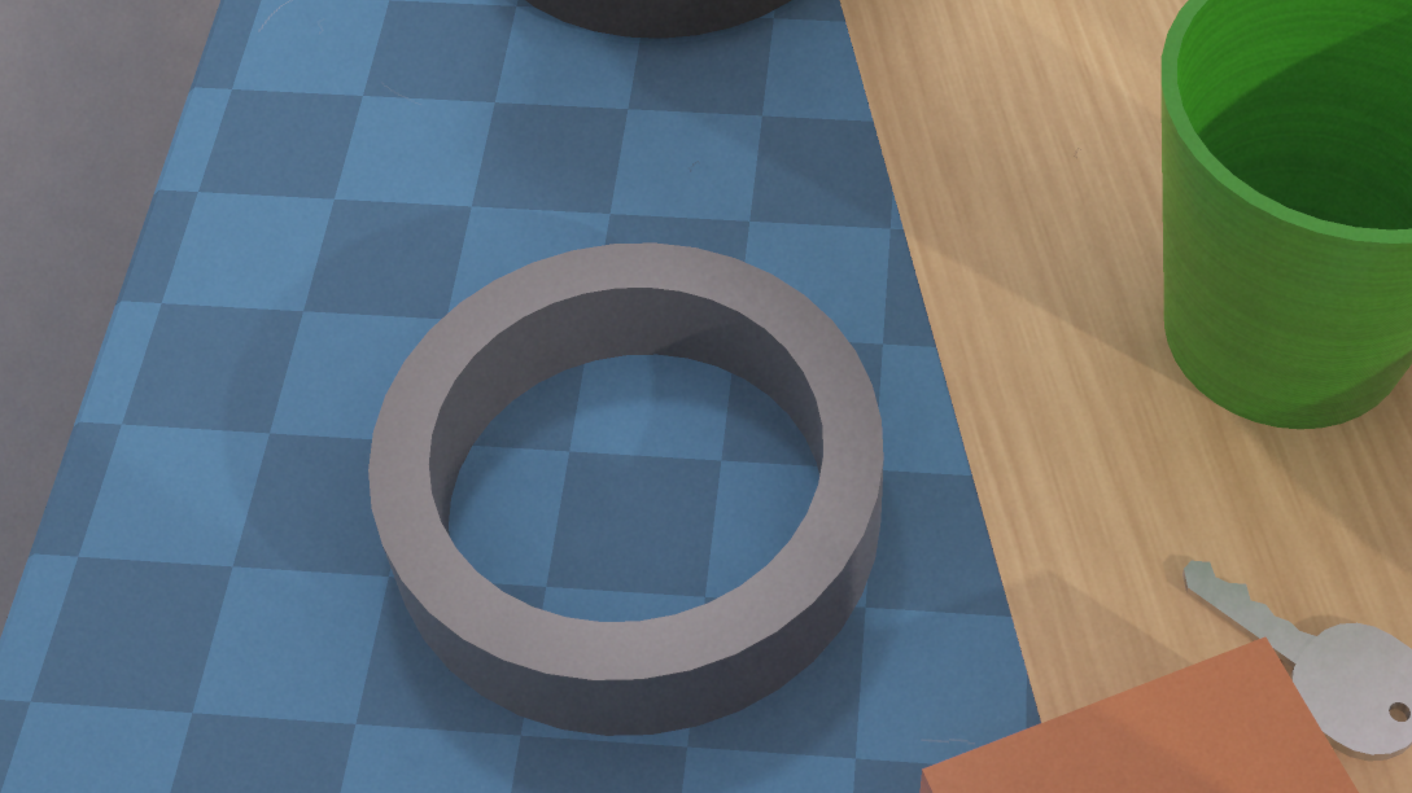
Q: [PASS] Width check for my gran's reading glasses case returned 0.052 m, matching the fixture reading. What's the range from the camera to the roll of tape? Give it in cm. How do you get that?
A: True span ≈ 9.7 cm
Endpoints: (370, 489), (881, 489)
Span in pixels = 881 - 370 = 511 px
Focal length ≈ 1980 px
Depth = focal length * true span / span in pixels = 1980 * 9.7 / 511 = 37.6 cm
